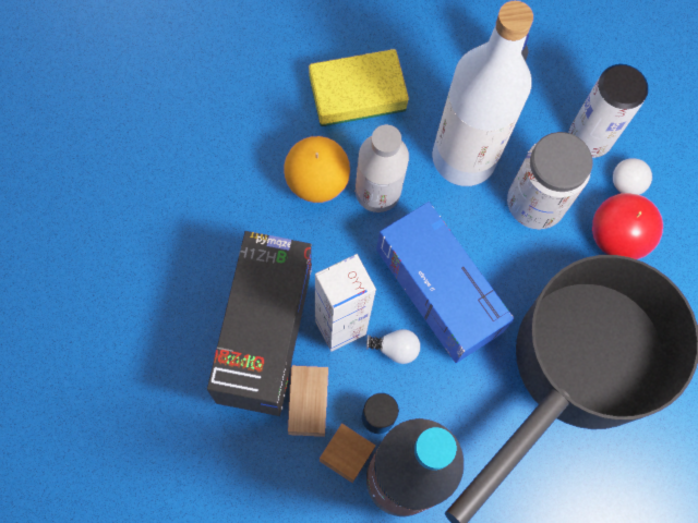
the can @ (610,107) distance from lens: 99.9 centimetres
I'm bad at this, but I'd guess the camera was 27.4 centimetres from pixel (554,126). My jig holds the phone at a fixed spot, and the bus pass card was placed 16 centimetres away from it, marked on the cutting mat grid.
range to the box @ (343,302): 86.5 centimetres
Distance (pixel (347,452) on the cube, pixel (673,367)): 35.7 centimetres
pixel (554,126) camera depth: 112.9 centimetres
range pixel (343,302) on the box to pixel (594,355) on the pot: 33.4 centimetres
